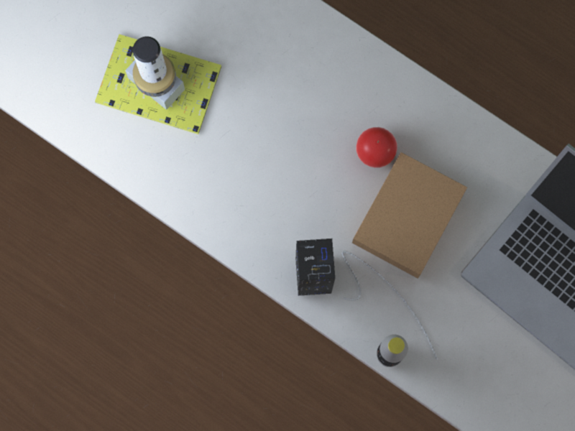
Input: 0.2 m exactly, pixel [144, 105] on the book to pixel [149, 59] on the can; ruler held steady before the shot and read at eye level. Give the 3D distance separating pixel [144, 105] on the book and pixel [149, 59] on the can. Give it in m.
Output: 0.2 m
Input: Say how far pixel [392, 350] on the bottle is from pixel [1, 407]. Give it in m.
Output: ~1.1 m
